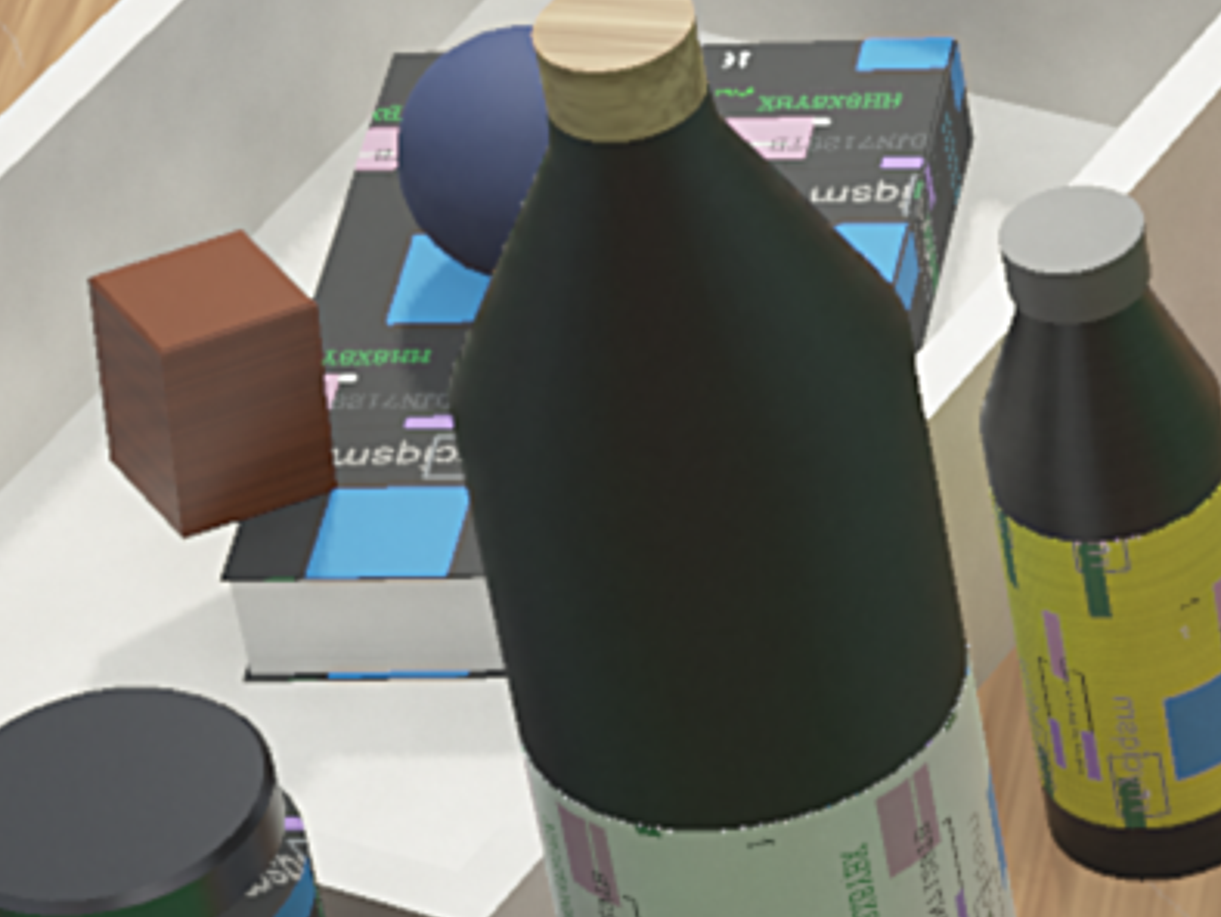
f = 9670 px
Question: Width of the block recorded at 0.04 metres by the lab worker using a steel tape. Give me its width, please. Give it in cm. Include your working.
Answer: Physical size = 4.0 cm, as given
There's nothing to calculate: the width is 4.0 cm.
